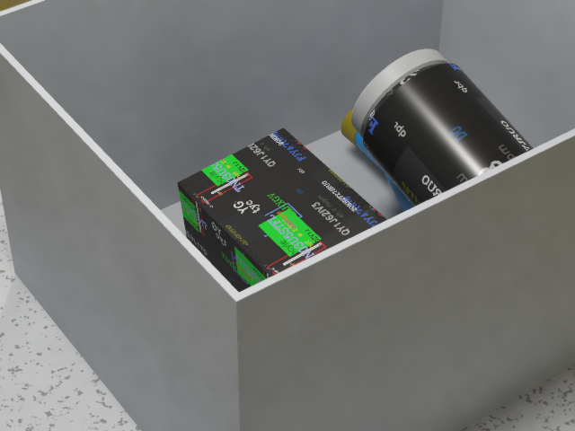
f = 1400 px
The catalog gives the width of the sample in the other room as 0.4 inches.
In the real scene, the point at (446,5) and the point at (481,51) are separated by 1.9 inches, point to point.
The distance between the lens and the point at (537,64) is 41.8 inches.
